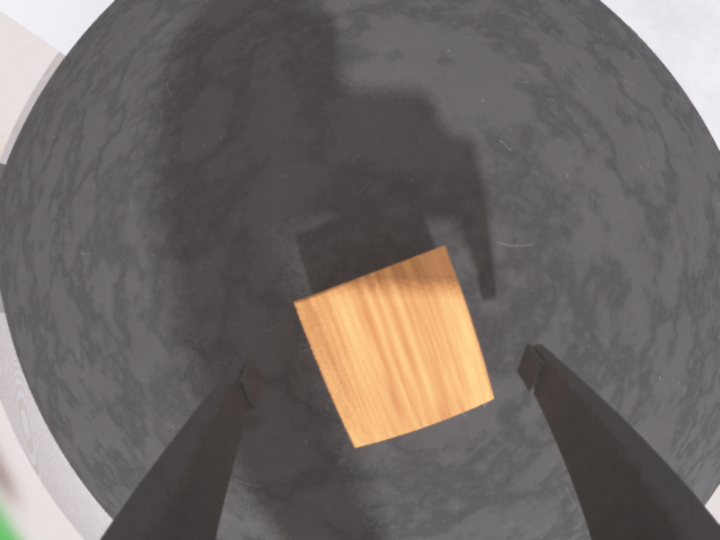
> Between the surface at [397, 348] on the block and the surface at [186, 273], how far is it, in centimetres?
12.9 cm.
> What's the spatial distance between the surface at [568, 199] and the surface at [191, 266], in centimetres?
22.8 cm.
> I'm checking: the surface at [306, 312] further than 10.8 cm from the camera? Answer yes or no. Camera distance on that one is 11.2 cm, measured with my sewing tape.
Yes.
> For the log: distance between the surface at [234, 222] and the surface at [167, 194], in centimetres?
6.4 cm.
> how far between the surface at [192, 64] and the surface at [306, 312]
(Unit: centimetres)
22.9 cm.
